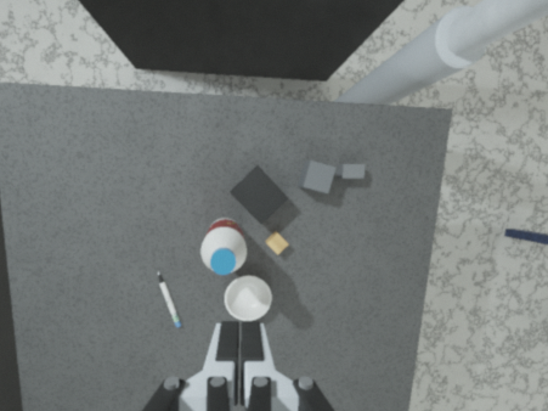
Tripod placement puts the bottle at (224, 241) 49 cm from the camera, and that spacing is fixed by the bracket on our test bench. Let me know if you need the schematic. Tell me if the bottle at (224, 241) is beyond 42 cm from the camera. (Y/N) Y.
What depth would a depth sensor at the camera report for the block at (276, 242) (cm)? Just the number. 67.4
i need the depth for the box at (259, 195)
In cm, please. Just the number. 63.5
